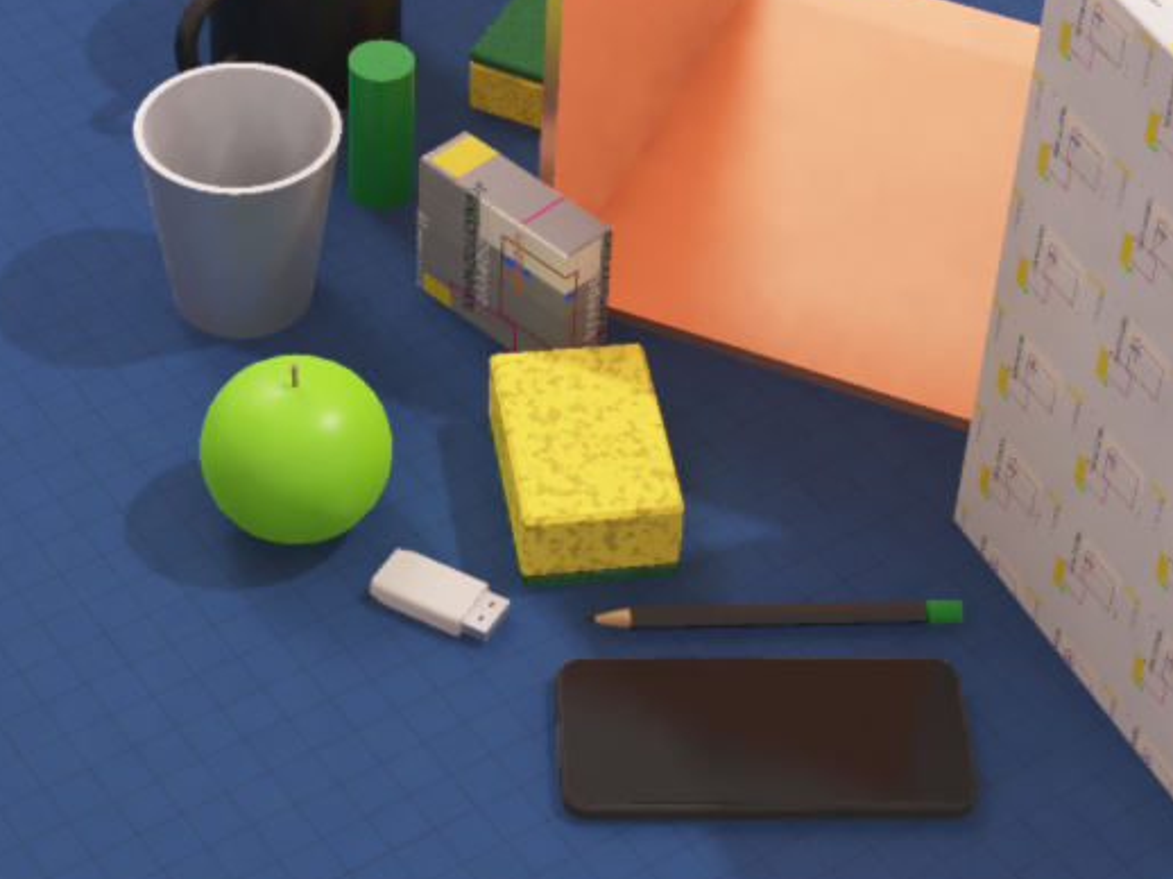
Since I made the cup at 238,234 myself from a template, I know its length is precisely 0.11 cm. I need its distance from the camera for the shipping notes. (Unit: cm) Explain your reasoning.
0.11 cm can't be right, so I'll go by the picture.
Physical span ~ 11.1 cm
Edge pixels: (237, 64), (237, 336)
Apparent span = 336 - 64 = 272 px
Focal length ~ 3290 px
Depth = focal length * physical span / apparent span = 3290 * 11.1 / 272 = 134.3 cm
